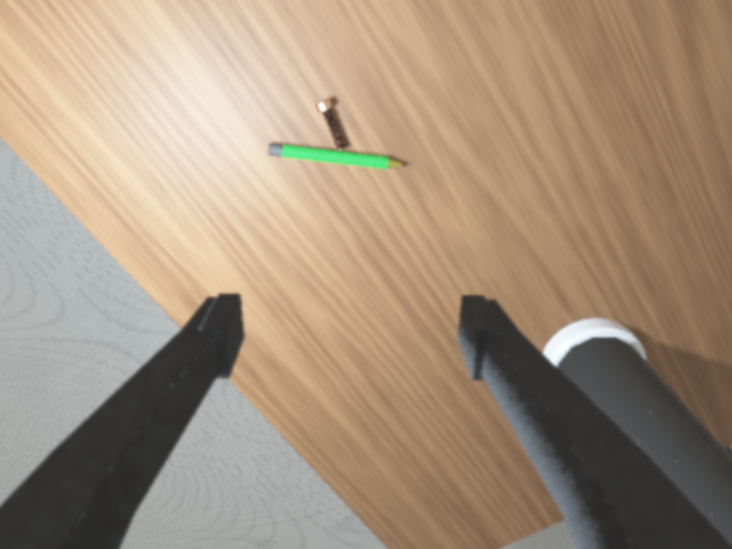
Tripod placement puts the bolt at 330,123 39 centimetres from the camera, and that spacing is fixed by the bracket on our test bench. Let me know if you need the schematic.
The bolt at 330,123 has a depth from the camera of 39 centimetres.
